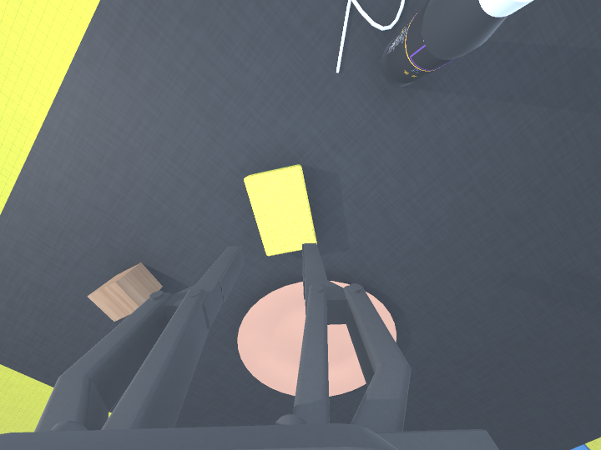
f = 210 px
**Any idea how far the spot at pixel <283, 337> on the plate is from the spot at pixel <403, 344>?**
20.2 cm.

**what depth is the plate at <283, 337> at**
34.6 cm.

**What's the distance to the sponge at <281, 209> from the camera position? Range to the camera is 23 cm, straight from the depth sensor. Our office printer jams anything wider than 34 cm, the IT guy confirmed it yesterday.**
23 cm.

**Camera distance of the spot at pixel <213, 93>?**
21.3 cm.

